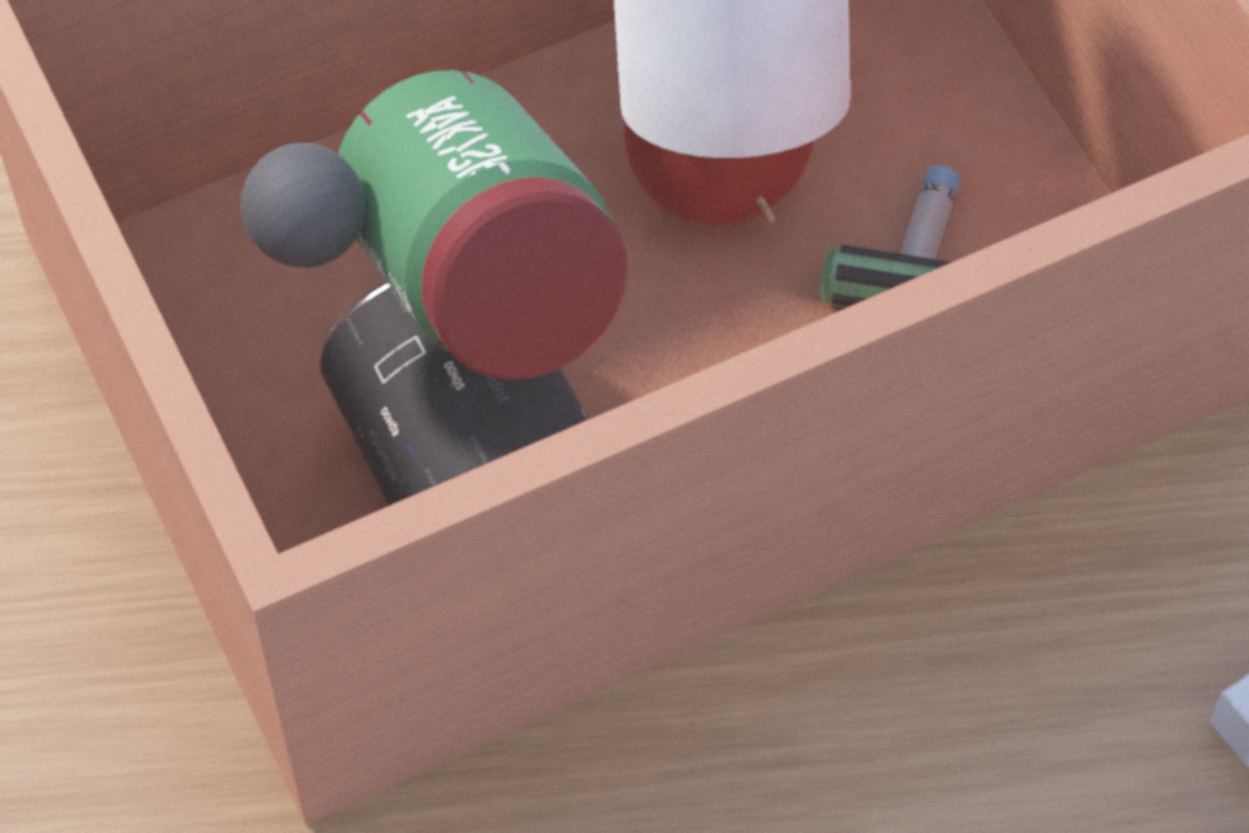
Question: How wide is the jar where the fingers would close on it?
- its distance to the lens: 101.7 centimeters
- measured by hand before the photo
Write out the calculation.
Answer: Distance = 101.7 cm (your figure)
Opposite edges: (396, 294), (563, 155)
Size in pixels = √((563 - 396)² + (294 - 155)²) = 217 px
Focal length ≈ 3240 px
Real size = distance · size in pixels / focal length = 101.7 · 217 / 3240 = 6.8 cm
